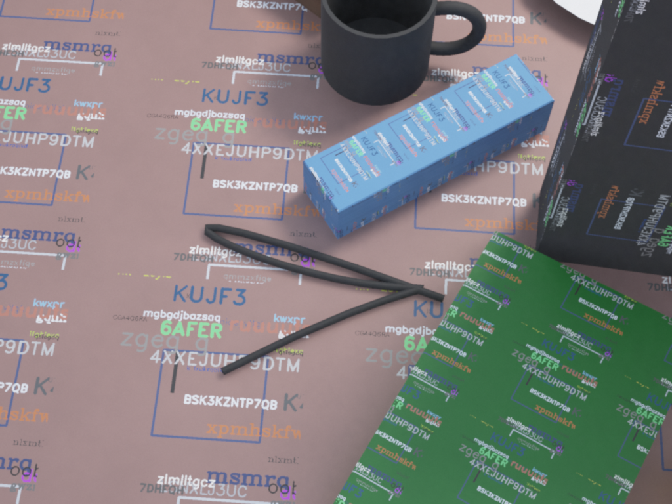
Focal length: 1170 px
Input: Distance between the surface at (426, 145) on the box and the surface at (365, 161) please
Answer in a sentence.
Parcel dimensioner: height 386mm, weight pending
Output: The straight-line distance between the surface at (426, 145) on the box and the surface at (365, 161) is 43mm.
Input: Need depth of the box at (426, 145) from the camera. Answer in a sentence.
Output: Along the camera's viewing axis, the box at (426, 145) is 777mm out.
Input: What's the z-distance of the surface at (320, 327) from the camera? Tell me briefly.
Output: The depth of the surface at (320, 327) is 753mm.
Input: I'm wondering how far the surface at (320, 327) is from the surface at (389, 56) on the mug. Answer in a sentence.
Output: Going straight from the surface at (389, 56) on the mug to the surface at (320, 327) covers 189mm.
